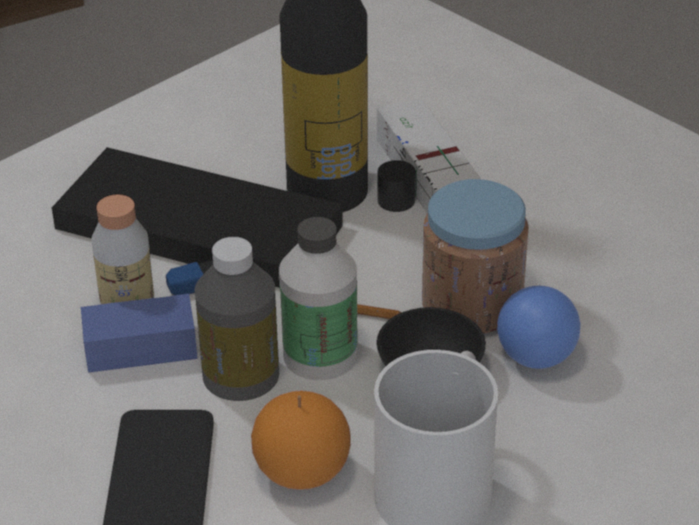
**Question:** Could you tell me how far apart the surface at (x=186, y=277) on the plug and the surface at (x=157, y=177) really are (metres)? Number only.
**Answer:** 0.138

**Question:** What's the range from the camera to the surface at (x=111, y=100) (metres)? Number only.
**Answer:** 2.914

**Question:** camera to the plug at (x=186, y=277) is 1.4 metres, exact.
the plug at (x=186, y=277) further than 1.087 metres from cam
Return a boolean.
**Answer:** True

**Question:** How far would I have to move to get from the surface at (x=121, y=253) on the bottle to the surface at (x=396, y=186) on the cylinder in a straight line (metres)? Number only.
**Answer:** 0.276

